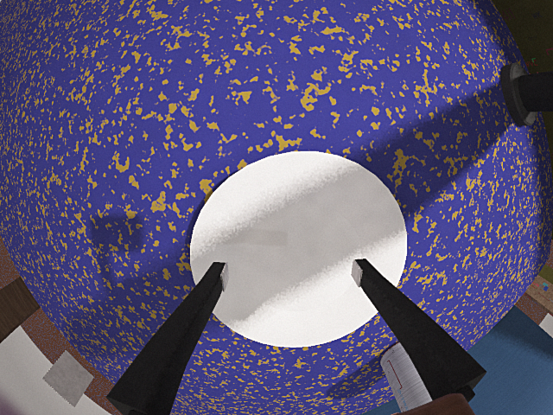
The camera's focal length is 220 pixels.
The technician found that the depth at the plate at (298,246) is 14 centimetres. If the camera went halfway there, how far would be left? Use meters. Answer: Going by the figure you gave, it's 0.07 meters.
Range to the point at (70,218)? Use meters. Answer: The depth is 0.138 meters.
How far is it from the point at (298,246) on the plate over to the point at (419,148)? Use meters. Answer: 0.107 meters
